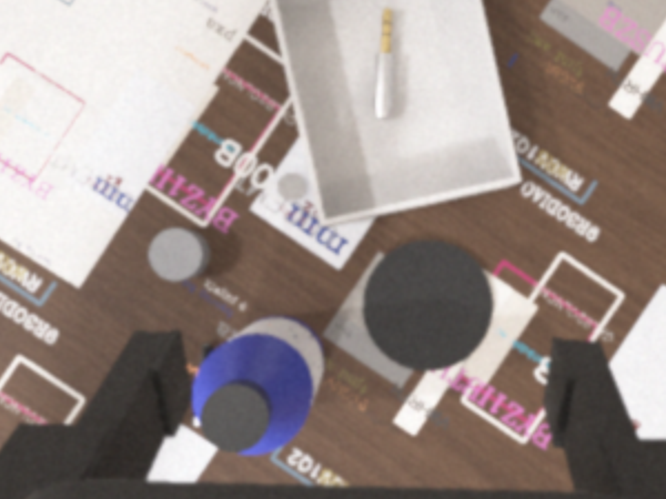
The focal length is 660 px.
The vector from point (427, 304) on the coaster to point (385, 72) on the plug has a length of 153 mm.
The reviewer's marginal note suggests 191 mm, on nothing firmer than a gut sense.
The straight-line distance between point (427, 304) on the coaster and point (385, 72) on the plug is 153 mm.
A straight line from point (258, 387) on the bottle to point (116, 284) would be 180 mm long.
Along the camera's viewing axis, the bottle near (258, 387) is 302 mm out.
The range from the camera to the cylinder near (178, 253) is 419 mm.
